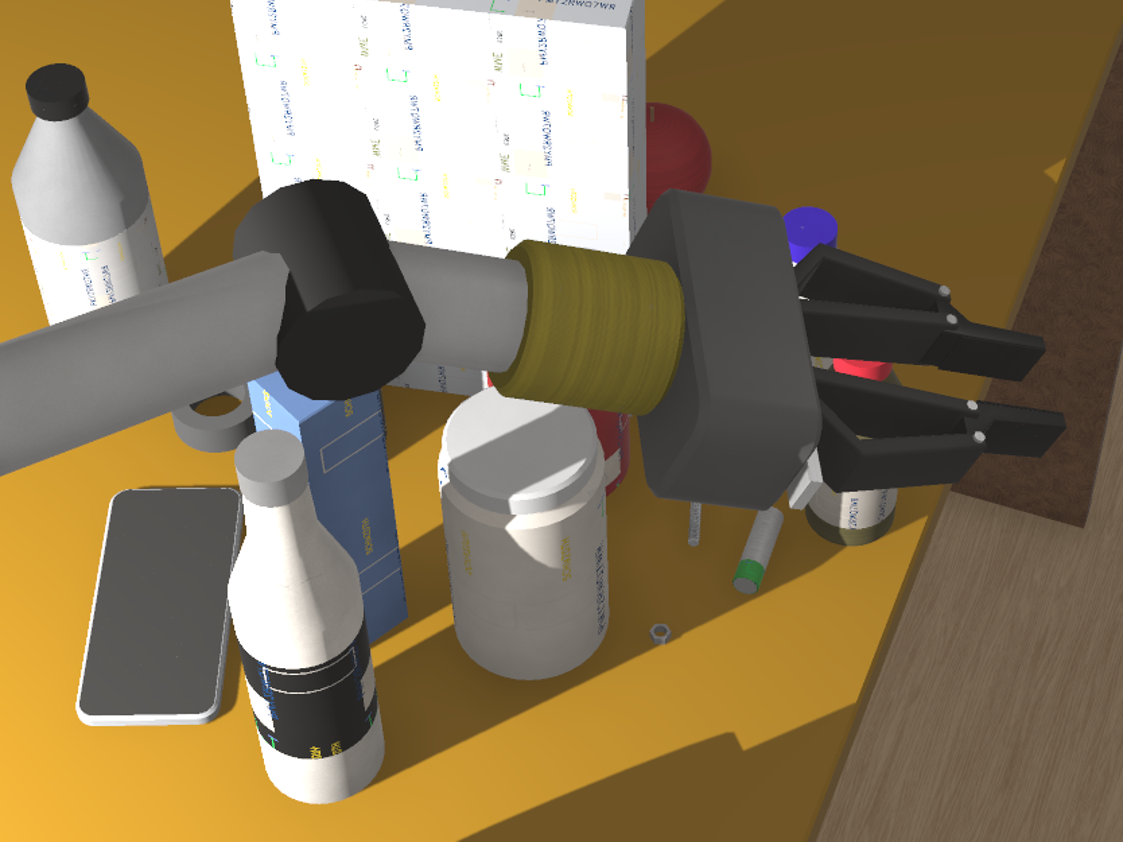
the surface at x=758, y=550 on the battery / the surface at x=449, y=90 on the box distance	29.1 centimeters
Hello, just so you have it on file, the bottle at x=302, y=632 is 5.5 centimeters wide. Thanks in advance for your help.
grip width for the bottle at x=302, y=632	5.5 centimeters
